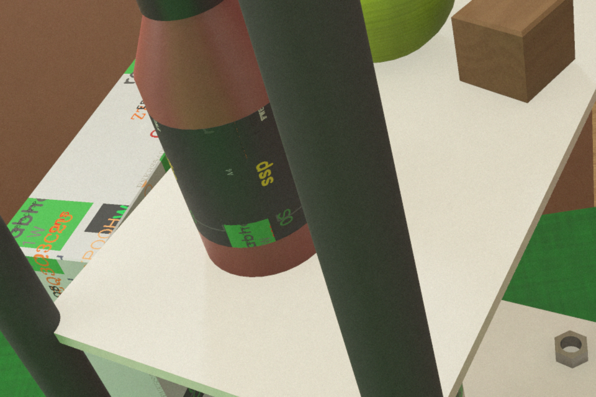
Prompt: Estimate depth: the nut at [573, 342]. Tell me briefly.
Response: The nut at [573, 342] sits about 56.7 cm away.

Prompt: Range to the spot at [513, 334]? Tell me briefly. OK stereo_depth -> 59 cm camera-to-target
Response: According to the information above, 59 cm.

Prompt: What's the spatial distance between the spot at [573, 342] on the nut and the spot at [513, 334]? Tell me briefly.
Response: I get 3.9 cm.

